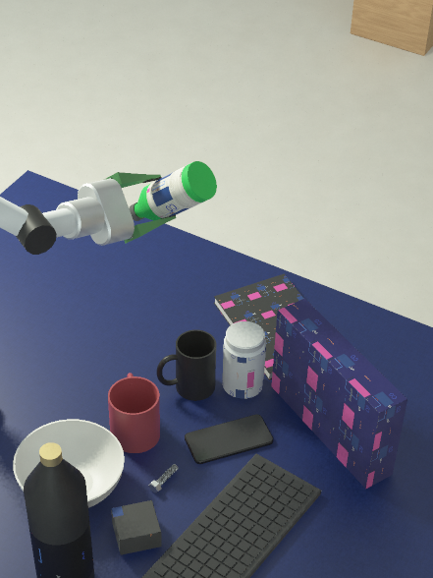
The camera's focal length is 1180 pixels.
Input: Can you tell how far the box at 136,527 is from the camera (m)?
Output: ~1.83m
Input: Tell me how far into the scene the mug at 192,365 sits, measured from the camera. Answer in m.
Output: ~2.03m
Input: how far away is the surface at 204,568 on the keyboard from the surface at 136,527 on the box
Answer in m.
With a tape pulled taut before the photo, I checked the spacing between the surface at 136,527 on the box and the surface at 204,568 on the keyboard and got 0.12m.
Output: 0.12m
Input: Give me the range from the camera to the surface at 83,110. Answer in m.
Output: ~3.7m
